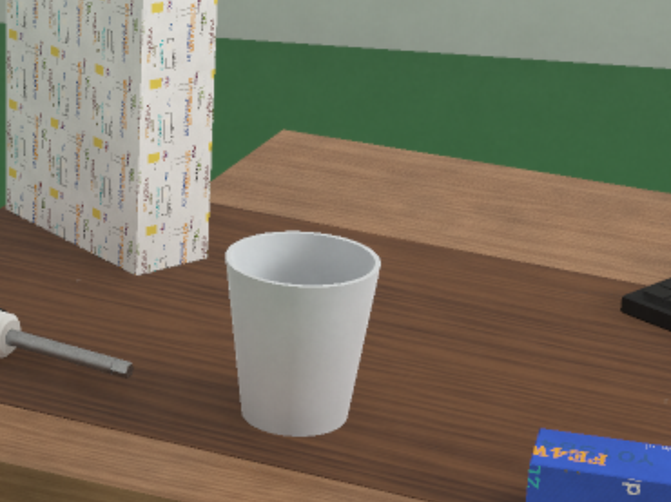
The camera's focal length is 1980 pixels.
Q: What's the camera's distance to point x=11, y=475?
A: The depth is 106.2 centimetres.
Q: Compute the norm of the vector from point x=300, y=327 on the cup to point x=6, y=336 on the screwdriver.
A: About 20 centimetres.
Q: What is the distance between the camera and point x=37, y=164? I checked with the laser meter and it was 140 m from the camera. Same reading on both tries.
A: I think there's been a mix-up: it looks like 137.6 centimetres, not 140 m.
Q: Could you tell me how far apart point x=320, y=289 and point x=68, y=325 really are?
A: Somewhere around 23.4 centimetres.
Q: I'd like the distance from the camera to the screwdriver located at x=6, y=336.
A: 116.9 centimetres from the camera.
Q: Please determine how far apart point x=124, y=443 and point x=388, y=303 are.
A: About 26.7 centimetres apart.
